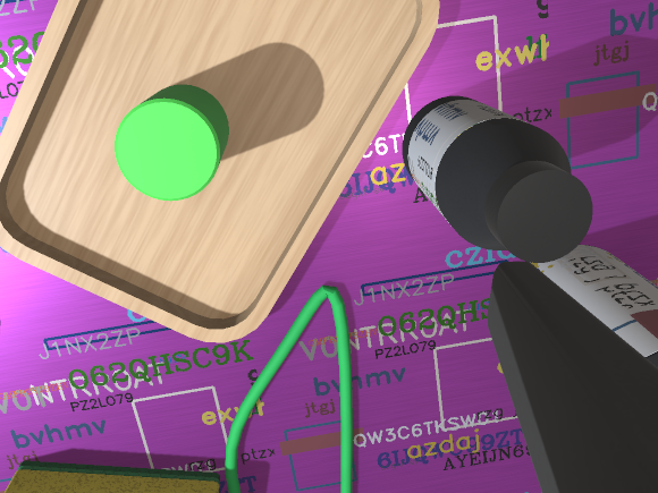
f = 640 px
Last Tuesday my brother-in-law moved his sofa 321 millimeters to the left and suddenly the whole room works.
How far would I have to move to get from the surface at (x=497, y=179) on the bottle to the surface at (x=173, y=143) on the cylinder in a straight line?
118 millimeters
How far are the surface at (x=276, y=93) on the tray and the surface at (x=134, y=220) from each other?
89 millimeters
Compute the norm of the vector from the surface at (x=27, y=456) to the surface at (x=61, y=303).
93 millimeters
